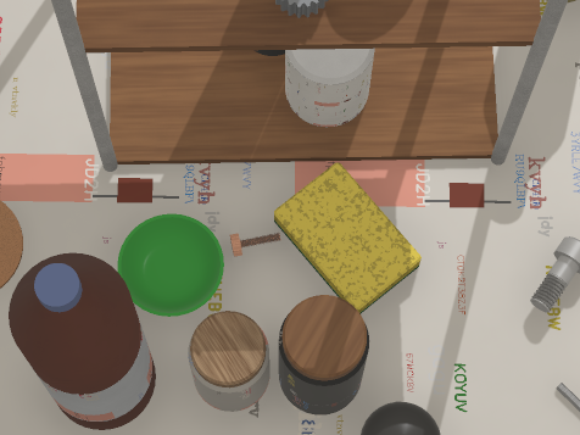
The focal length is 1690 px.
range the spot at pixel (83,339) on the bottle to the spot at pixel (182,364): 26.9 centimetres
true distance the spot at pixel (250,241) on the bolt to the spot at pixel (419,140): 17.5 centimetres
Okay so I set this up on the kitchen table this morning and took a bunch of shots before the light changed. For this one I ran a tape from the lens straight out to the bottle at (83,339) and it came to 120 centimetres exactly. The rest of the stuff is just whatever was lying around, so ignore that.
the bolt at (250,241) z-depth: 148.6 centimetres
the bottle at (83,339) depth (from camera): 120 centimetres
